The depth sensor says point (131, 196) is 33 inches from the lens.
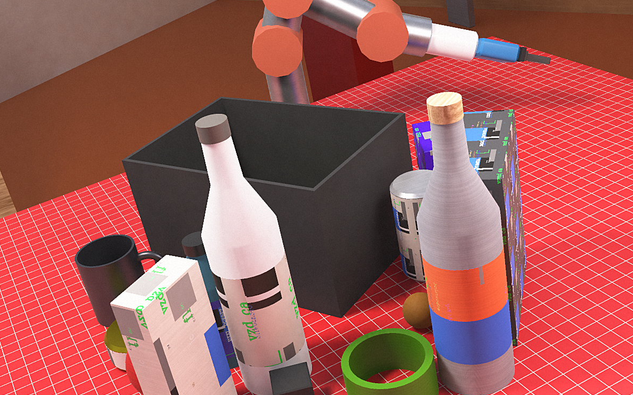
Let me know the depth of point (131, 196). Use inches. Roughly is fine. 33 inches
